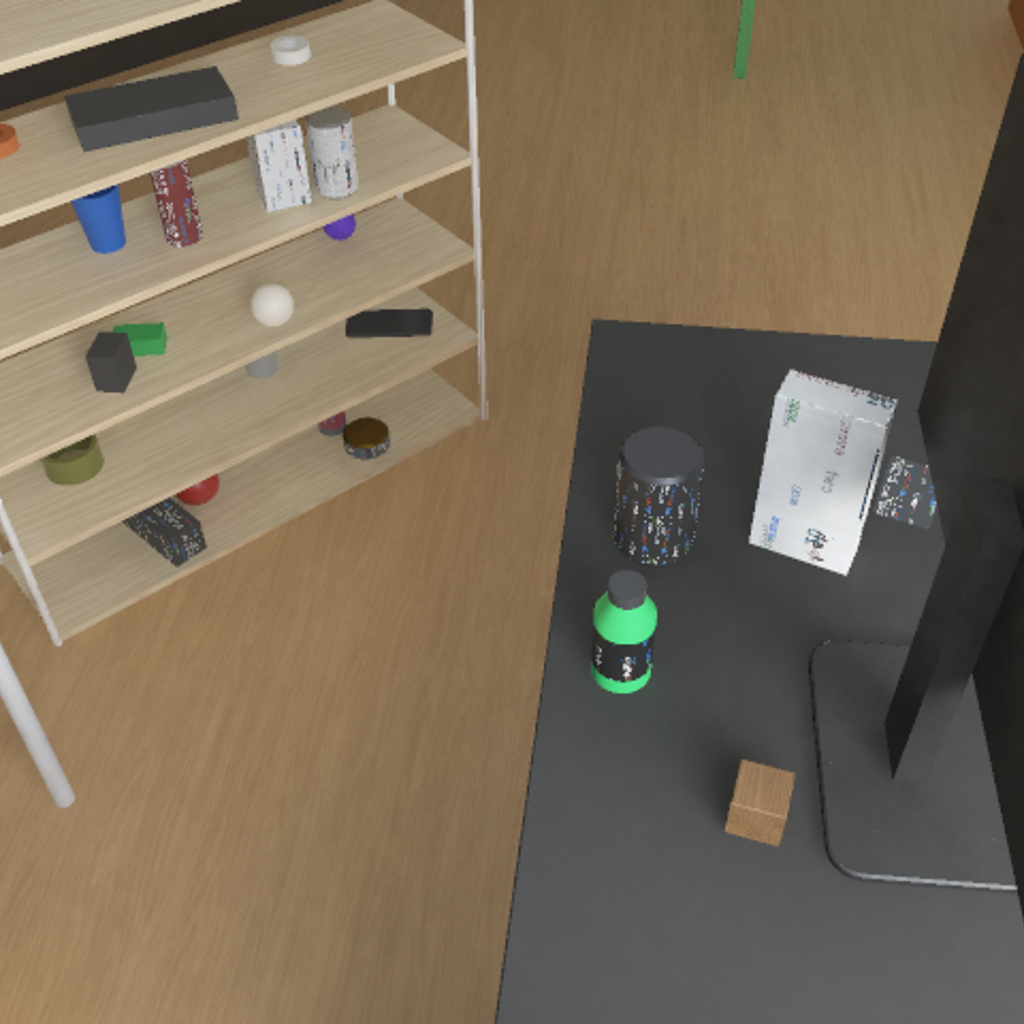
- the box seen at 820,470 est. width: 92 millimetres
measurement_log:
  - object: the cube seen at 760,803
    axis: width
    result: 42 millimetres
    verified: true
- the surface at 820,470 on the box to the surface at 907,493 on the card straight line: 194 millimetres
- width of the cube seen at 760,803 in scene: 42 millimetres
